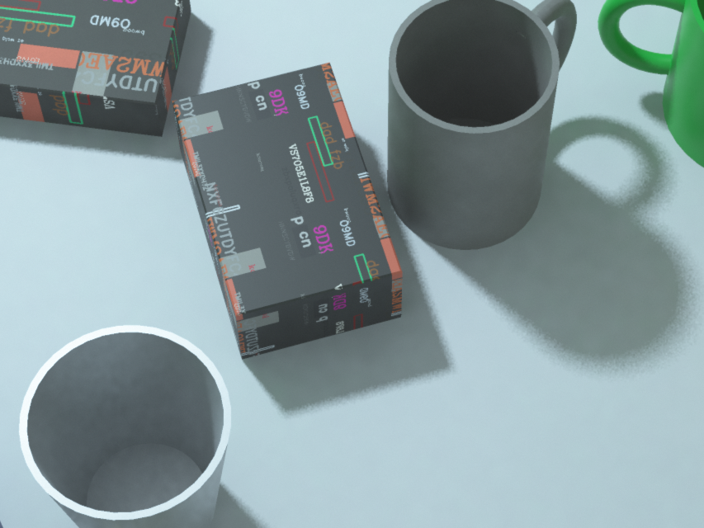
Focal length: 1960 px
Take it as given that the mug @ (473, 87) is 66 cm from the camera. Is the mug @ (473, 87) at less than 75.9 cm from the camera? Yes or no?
yes
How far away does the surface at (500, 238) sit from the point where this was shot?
65.4 cm
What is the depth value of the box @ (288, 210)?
62.6 cm
